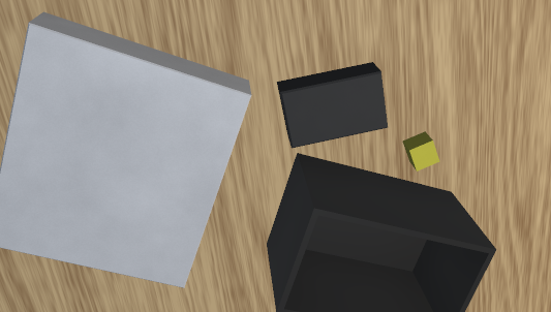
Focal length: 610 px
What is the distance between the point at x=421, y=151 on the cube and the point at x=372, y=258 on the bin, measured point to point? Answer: My estimate is 99mm.
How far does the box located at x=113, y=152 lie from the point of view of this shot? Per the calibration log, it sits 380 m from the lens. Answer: I think there's been a mix-up: it looks like 377mm, not 380 m.
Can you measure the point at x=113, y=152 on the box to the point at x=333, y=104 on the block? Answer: Estimated: 138mm.
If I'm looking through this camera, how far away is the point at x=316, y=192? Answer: 369mm or so.
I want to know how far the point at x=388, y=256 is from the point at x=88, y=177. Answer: Just about 226mm.
